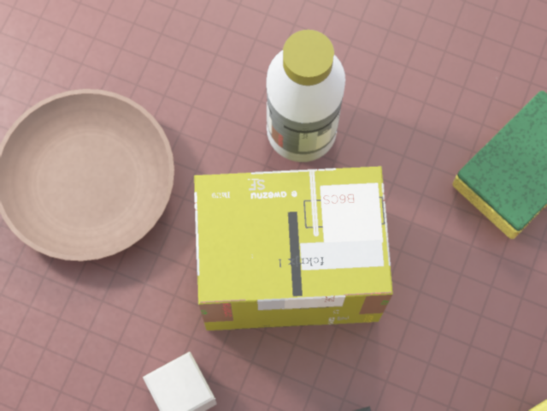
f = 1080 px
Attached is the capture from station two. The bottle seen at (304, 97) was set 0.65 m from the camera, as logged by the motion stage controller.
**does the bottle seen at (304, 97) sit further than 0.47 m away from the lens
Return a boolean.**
true

